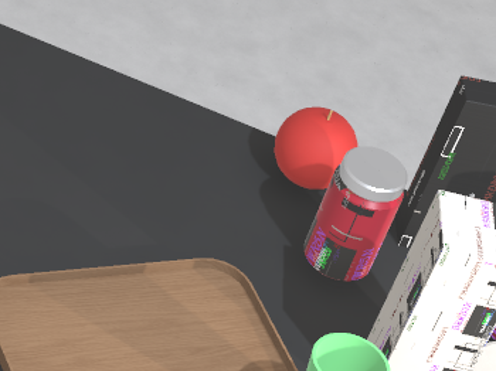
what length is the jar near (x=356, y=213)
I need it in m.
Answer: I'd say 0.12 meters.
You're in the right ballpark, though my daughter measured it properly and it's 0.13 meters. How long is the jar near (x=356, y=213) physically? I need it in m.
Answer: You said it's 0.13 meters.
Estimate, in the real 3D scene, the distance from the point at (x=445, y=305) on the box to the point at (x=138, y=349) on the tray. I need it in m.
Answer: It comes to 0.27 meters.
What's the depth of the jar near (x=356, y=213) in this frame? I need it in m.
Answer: 1.88 meters from the camera.
